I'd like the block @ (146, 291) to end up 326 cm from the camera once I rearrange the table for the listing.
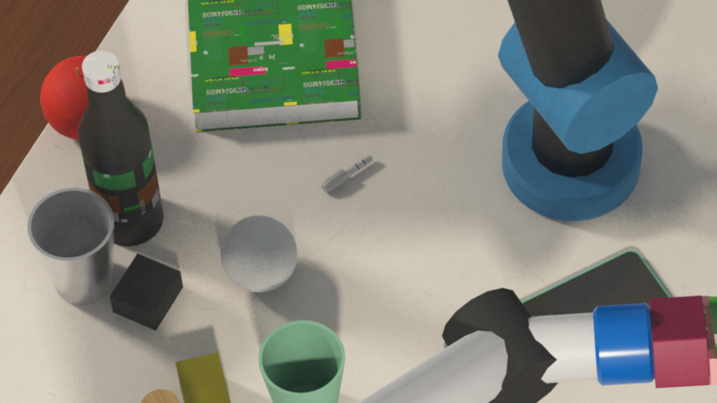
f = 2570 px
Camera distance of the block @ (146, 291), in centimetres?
222 cm
